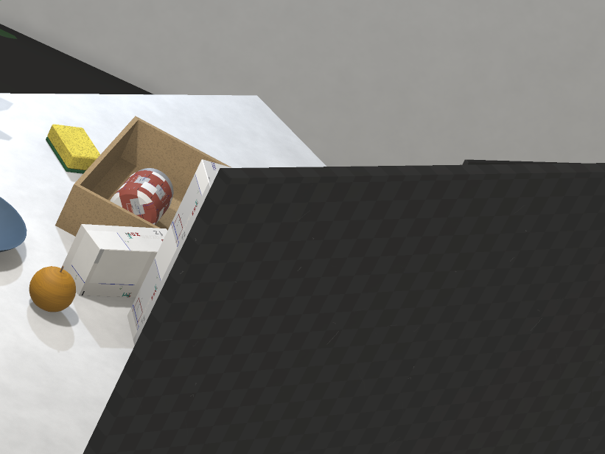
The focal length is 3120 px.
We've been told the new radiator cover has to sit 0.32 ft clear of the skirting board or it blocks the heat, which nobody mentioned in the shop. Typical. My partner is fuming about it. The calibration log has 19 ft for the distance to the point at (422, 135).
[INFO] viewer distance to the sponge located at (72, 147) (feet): 13
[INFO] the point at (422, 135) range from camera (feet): 19
